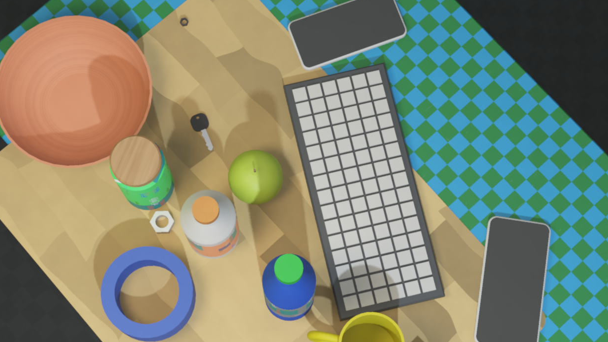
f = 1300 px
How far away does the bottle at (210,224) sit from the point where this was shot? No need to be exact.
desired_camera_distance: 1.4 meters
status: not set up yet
The camera is 1.5 meters from the bottle at (210,224).
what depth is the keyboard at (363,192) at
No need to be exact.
It's about 1.6 meters away.
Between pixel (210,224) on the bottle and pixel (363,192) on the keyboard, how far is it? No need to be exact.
Around 0.2 meters.
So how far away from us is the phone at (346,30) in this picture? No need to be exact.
It's 1.6 meters away.
